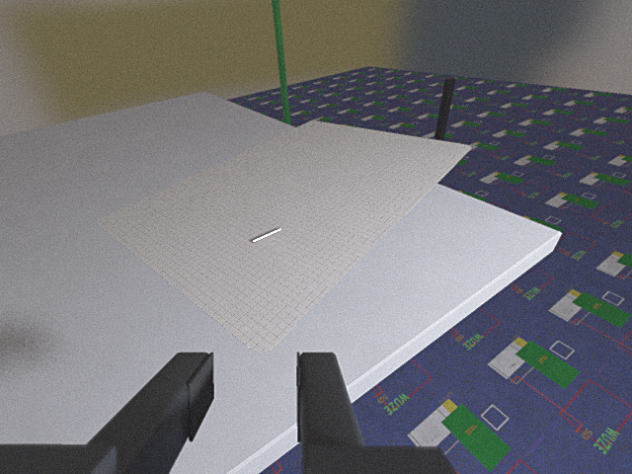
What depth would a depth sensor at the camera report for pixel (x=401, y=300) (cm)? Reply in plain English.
Its depth is about 31 centimeters.
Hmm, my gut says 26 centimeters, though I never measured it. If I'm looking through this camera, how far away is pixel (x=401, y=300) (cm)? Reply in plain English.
Pixel (x=401, y=300) sits about 31 centimeters away.
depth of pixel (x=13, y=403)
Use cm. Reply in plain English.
It's roughly 23 centimeters from the lens.
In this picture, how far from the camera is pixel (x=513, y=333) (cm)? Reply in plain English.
It's 124 centimeters away.
